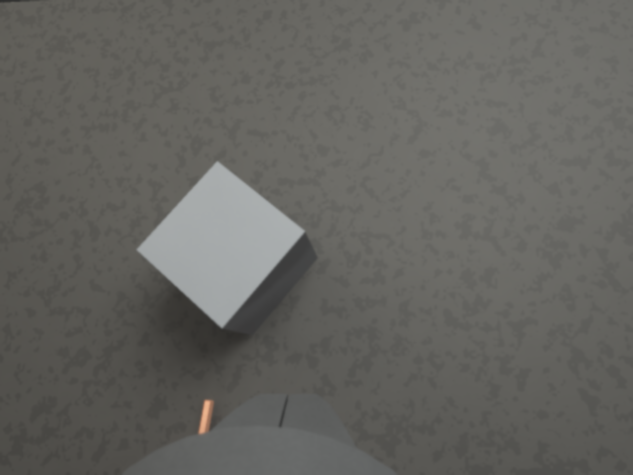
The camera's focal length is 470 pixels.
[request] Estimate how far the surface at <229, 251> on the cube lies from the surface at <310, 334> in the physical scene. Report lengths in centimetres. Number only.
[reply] 5.4
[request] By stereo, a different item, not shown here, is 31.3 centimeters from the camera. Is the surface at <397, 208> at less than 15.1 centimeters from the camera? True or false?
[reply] False
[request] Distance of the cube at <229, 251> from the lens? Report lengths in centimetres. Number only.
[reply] 15.9
